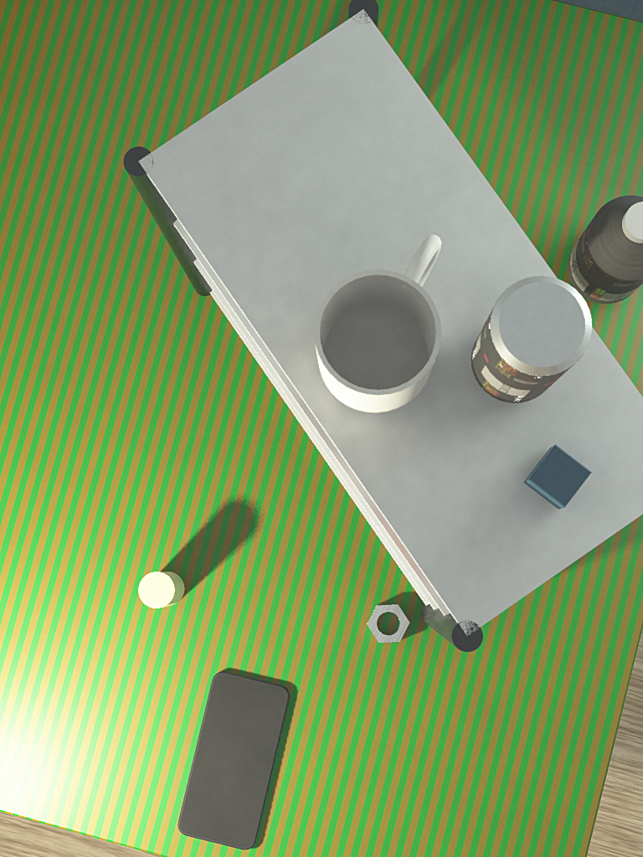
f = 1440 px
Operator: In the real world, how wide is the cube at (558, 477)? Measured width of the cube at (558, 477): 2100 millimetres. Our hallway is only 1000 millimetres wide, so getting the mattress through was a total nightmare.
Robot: It looks closer to 27 millimetres, so I'd double-check that 2100 millimetres.
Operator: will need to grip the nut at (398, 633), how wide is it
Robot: 32 millimetres
